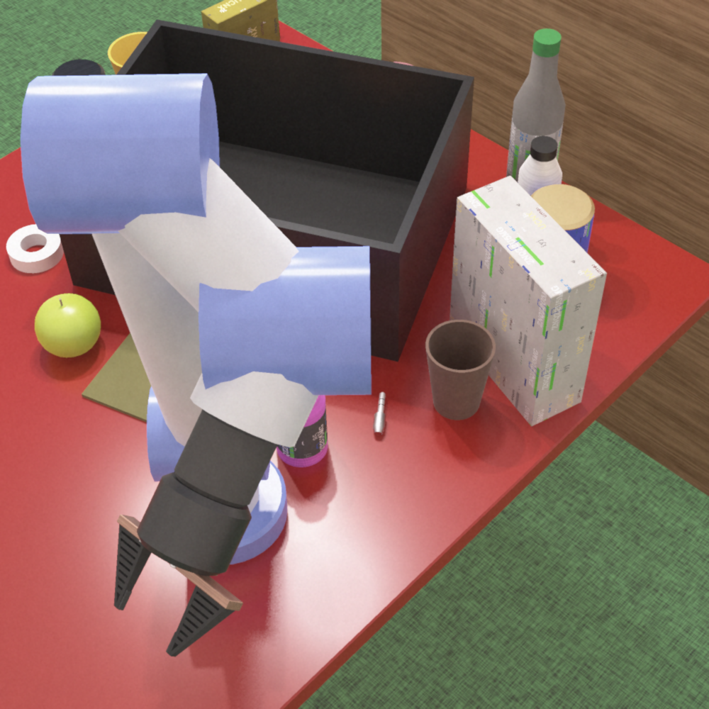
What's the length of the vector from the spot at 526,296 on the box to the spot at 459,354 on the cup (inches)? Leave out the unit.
5.4
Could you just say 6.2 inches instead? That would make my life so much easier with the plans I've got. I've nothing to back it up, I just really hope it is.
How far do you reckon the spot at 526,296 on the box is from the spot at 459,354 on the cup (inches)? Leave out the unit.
5.4
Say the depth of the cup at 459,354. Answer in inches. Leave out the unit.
51.1
